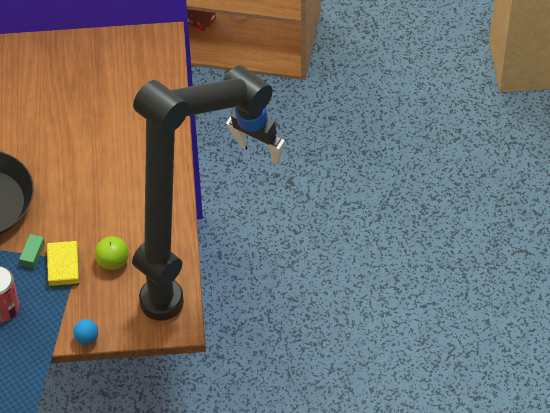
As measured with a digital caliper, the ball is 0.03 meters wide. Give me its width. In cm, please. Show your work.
Physical size: about 3.0 cm (your figure)
So the width is 3.0 cm.
